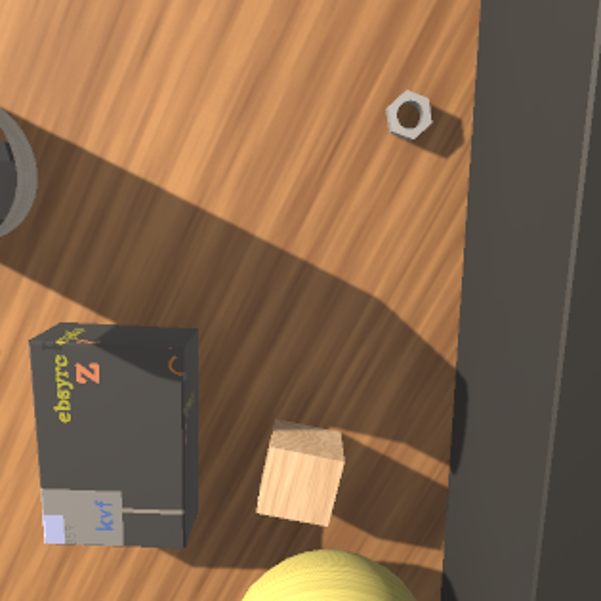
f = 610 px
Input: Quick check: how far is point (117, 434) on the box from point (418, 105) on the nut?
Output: 14.3 centimetres
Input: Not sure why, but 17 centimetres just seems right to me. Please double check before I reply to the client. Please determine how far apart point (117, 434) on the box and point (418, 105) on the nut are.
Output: 14.3 centimetres
